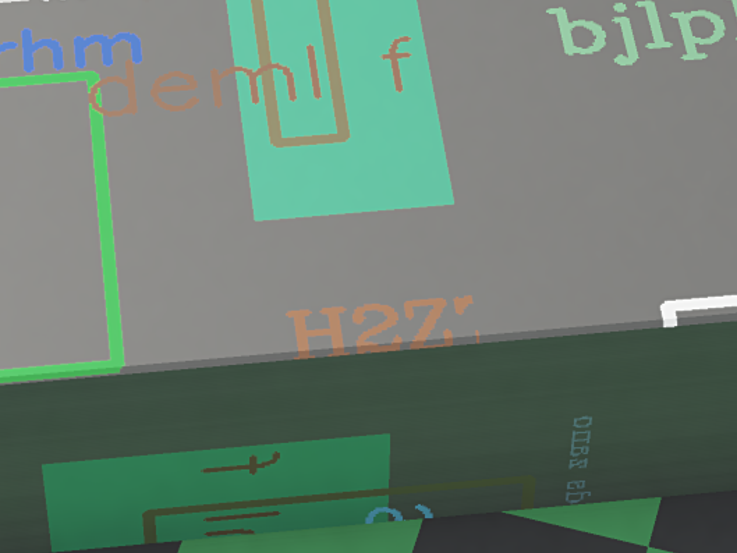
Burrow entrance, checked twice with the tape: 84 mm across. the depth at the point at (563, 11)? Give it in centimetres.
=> 47.8
